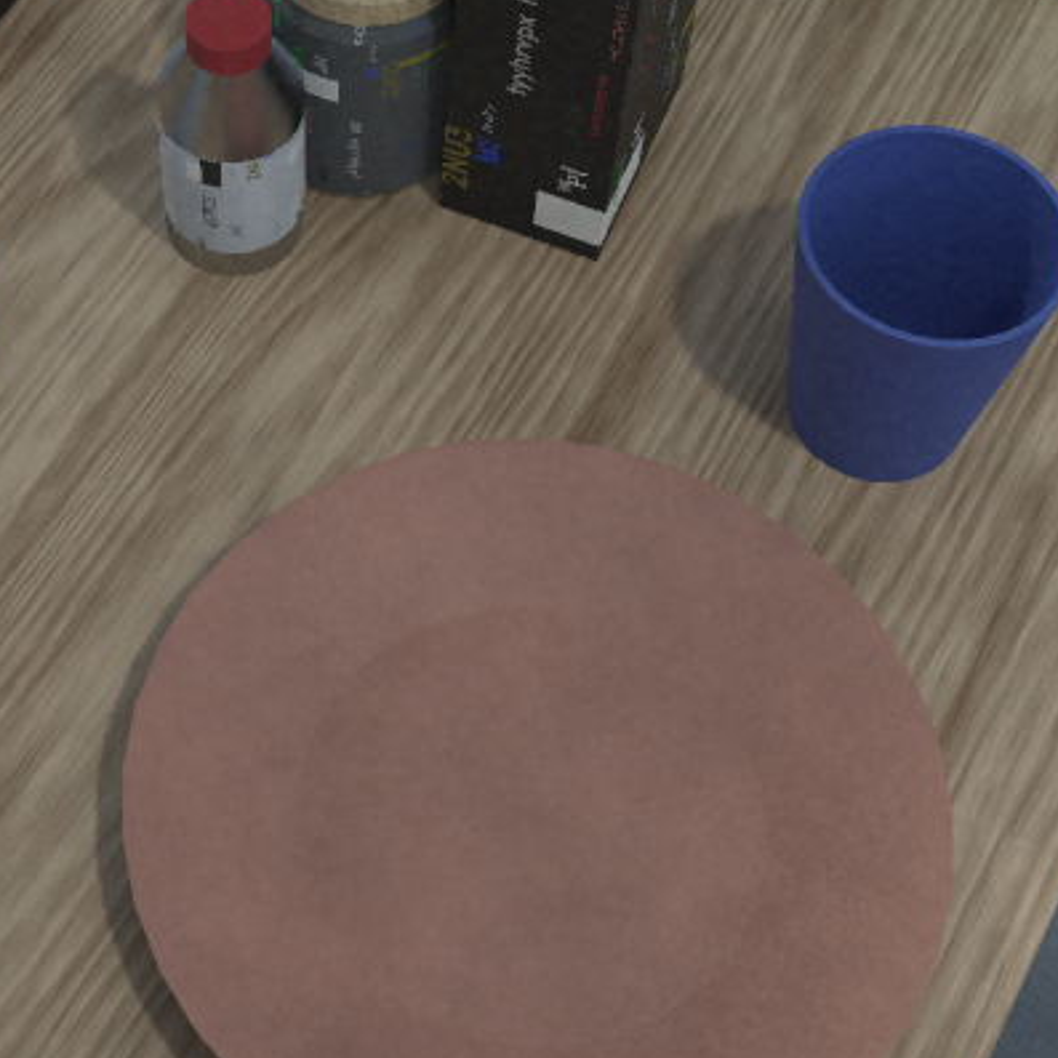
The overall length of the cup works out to 12.2 centimetres.
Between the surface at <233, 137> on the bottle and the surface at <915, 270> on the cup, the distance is 24.7 centimetres.
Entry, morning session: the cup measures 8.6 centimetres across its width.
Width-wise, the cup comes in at 8.6 centimetres.
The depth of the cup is 89 centimetres.
